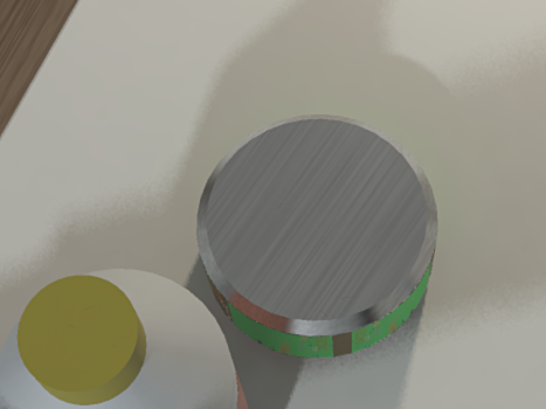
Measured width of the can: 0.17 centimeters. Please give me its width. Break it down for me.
0.17 centimeters can't be right, so I'll go by the picture.
Depth ≈ 41.6 cm
Endpoints: (197, 236), (436, 236)
Size in the image = 436 - 197 = 239 px
Focal length ≈ 1190 px
True size = depth · size in the image / focal length = 41.6 · 239 / 1190 = 8.4 cm
